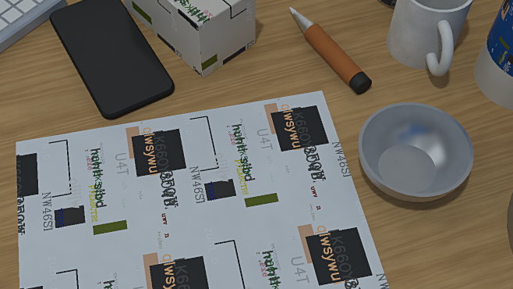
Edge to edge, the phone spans 7.6 cm.
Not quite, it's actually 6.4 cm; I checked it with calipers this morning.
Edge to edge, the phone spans 6.4 cm.
